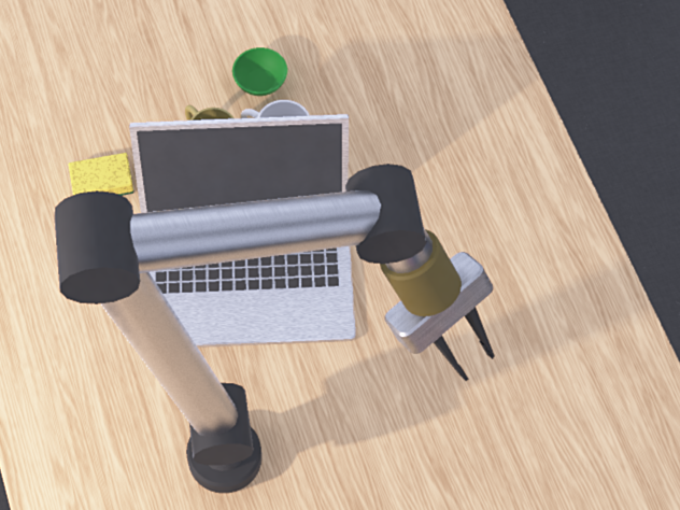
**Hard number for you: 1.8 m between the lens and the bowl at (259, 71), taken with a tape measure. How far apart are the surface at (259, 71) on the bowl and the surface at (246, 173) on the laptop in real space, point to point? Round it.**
0.2 m

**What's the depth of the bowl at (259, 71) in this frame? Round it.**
It's 1.8 m away.

